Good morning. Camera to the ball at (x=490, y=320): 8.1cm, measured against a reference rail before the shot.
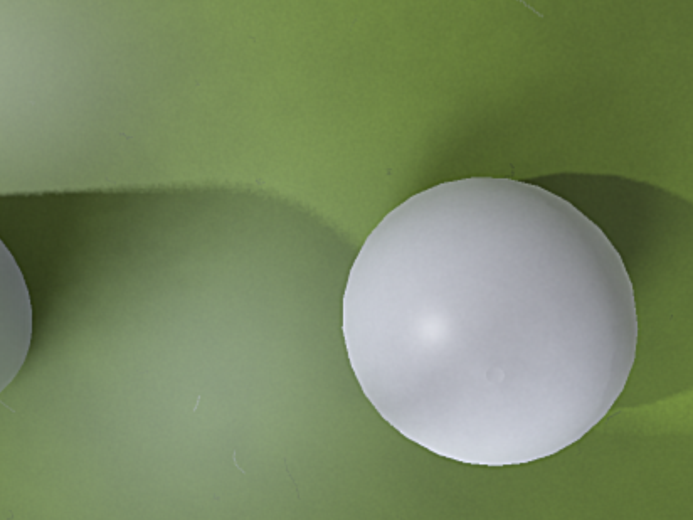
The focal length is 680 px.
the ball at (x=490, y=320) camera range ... 8.1cm
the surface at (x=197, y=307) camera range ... 12.9cm
